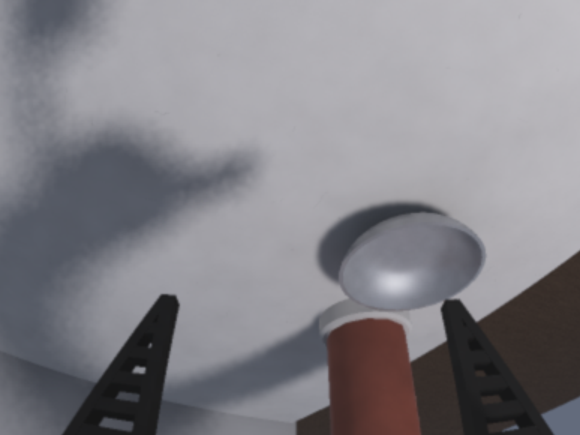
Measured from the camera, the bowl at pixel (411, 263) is 31.8 centimeters away.
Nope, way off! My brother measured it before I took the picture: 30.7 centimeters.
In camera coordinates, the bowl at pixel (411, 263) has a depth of 30.7 centimeters.
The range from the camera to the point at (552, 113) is 20.6 centimeters.
